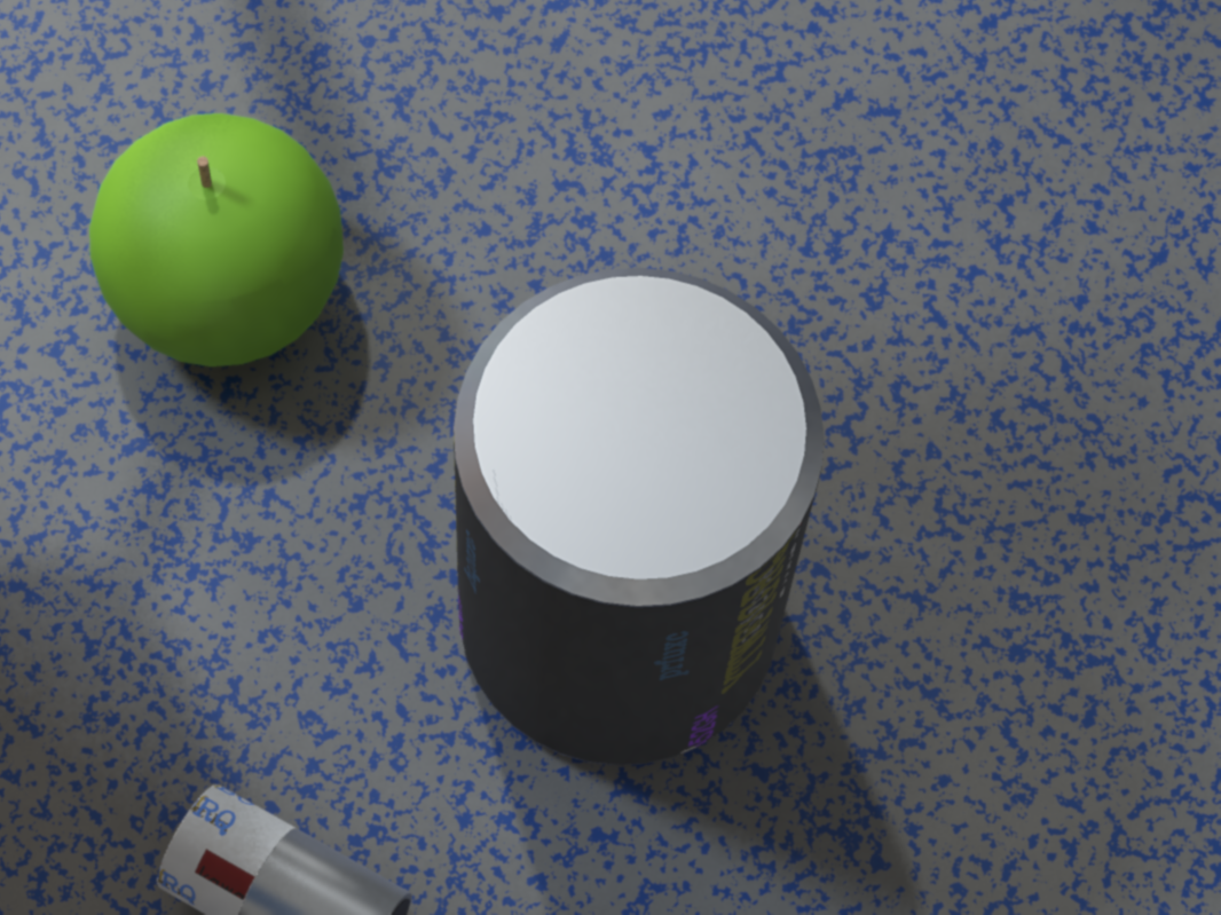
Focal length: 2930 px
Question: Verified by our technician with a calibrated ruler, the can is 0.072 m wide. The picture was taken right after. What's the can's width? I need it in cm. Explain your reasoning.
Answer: True size = 7.2 cm, as given
Answer: 7.2 cm
